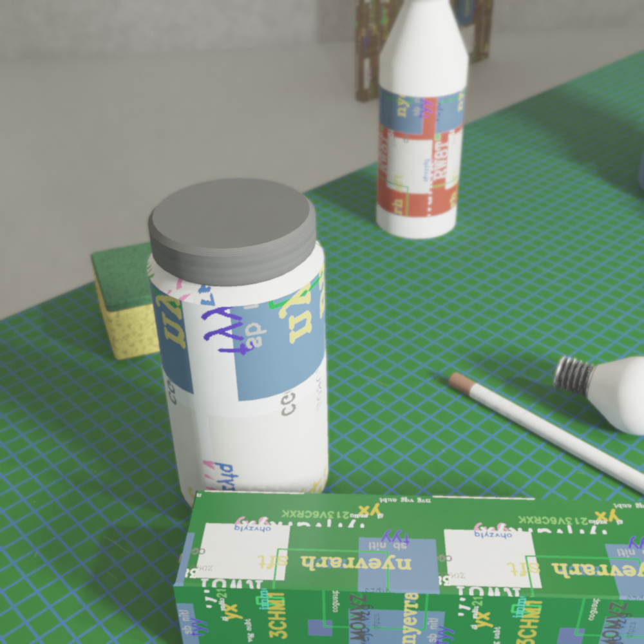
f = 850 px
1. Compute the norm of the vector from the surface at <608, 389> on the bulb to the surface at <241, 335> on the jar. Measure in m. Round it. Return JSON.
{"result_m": 0.19}
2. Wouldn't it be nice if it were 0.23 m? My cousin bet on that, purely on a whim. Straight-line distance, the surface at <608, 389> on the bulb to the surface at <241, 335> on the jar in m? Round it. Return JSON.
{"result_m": 0.19}
